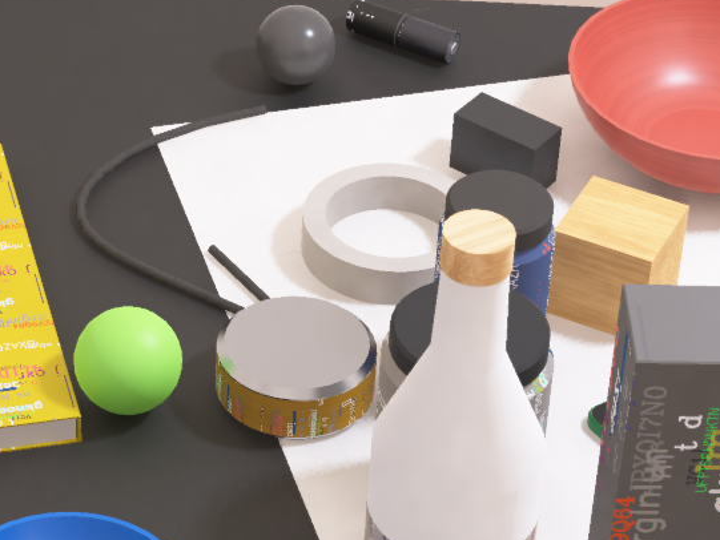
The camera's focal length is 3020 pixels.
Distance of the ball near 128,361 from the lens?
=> 156 cm
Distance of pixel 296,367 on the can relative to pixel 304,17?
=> 31 cm
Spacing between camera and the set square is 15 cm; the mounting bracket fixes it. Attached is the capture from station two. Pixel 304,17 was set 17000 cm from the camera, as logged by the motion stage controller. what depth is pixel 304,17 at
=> About 181 cm, going by the photo. Is 17000 cm a typo?
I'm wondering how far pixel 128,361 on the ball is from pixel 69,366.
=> 8 cm
